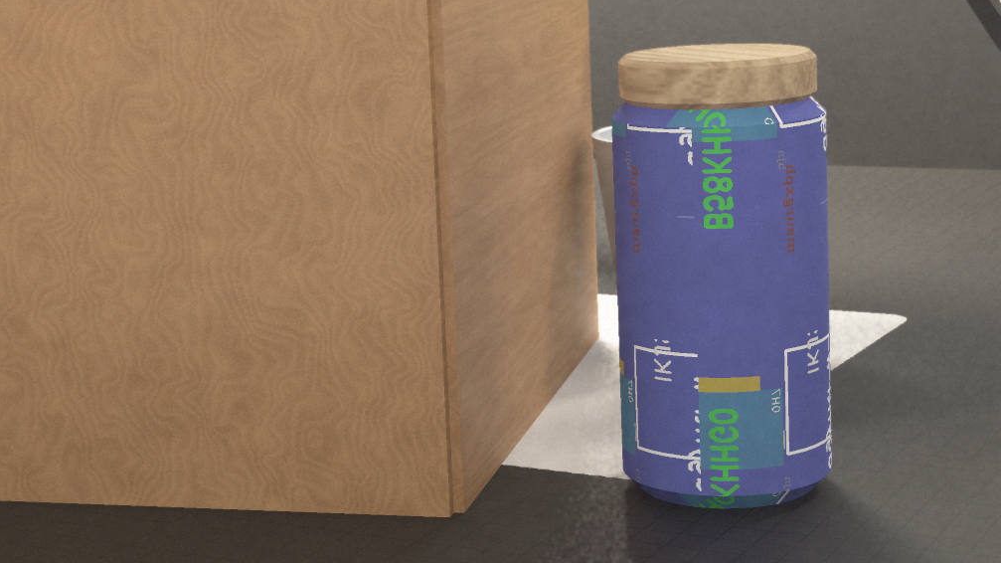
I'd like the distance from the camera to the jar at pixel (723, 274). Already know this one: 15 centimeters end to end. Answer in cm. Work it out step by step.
True size ≈ 15.0 cm (your figure)
Opposite edges: (716, 45), (731, 507)
Apparent size = sqrt((731 - 716)^2 + (507 - 45)^2) = 462 px
Focal length ≈ 2150 px
Depth = focal length * true size / apparent size = 2150 * 15.0 / 462 = 69.8 cm
